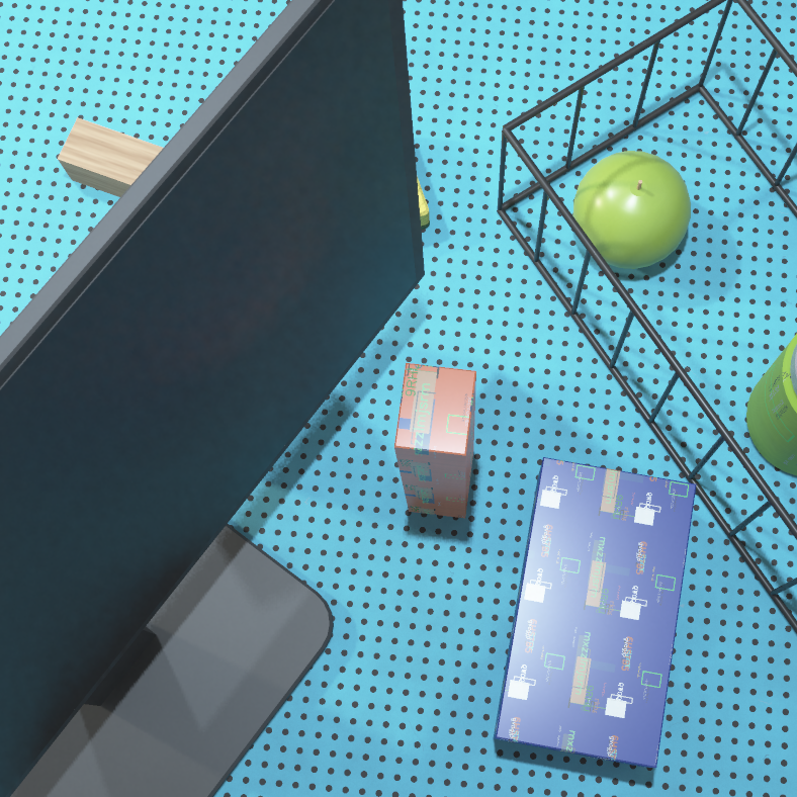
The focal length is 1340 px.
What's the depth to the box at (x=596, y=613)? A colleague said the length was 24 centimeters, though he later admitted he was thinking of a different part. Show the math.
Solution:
Real size ≈ 17.0 cm
Opposite edges: (574, 754), (622, 472)
Size in the image = √((622 − 574)² + (754 − 472)²) = 286 px
Distance = focal length × real size / size in the image = 1340 × 17.0 / 286 = 79.7 cm
